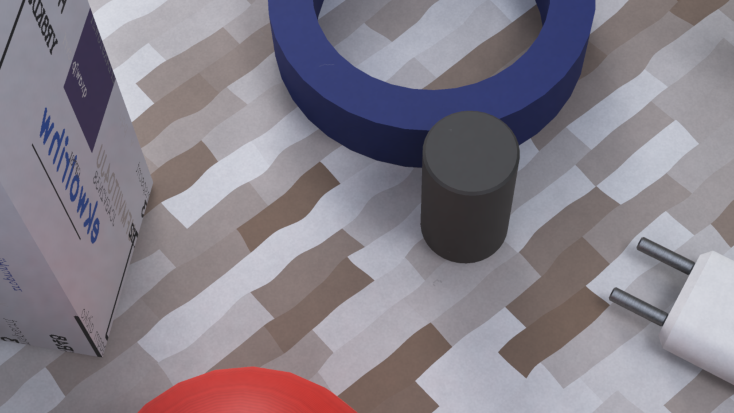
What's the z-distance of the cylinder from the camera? Around 0.363 metres.
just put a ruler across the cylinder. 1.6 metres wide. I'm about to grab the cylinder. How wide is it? Roughly 0.026 metres. The 1.6 metres figure must have the wrong number or unit.
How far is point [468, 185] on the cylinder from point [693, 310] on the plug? Around 0.077 metres.
